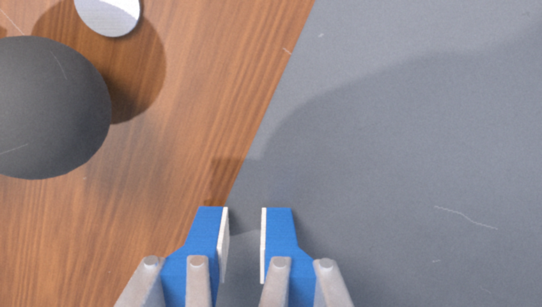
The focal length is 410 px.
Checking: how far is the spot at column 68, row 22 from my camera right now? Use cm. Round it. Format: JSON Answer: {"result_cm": 13}
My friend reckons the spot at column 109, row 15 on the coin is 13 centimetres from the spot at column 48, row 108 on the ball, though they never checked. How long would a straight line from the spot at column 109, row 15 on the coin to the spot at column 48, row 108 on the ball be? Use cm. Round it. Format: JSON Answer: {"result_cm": 4}
